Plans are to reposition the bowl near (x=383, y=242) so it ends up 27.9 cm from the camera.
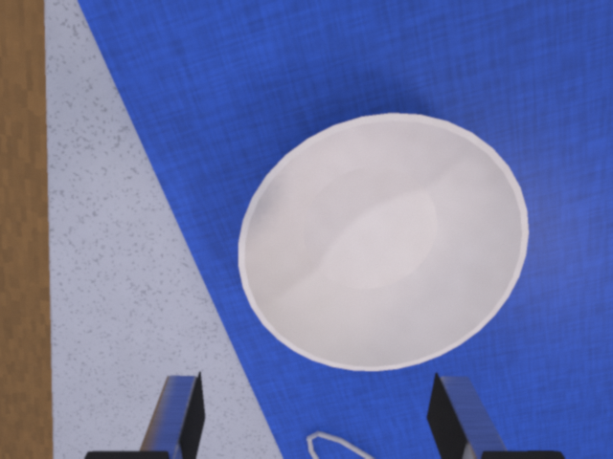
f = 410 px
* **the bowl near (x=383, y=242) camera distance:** 23.1 cm
